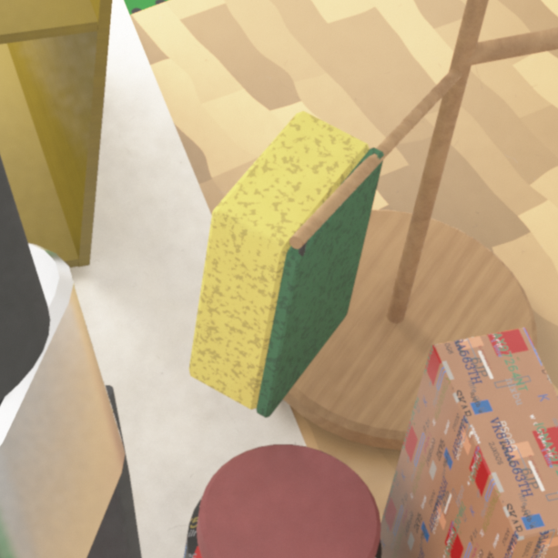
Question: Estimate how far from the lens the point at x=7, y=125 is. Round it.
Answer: 1.12 m

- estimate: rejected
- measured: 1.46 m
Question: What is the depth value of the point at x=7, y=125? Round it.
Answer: 1.46 m

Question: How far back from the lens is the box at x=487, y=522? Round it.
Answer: 1.07 m

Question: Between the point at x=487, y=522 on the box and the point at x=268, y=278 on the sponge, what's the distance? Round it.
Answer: 0.16 m

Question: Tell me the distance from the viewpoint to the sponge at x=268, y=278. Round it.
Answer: 1.1 m

